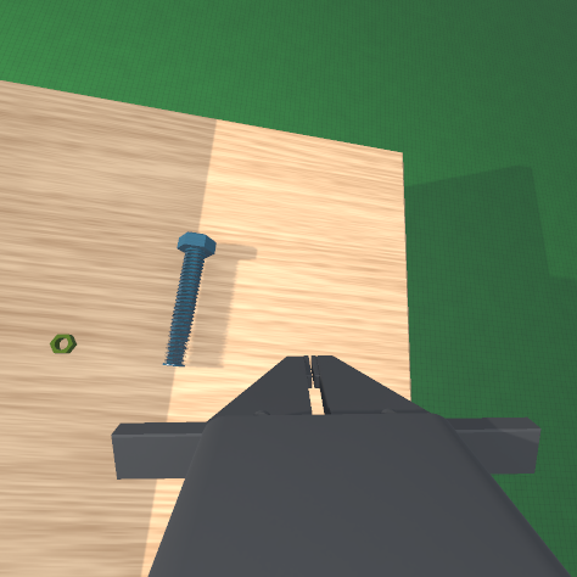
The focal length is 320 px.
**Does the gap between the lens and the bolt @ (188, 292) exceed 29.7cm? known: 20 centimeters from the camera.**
No.

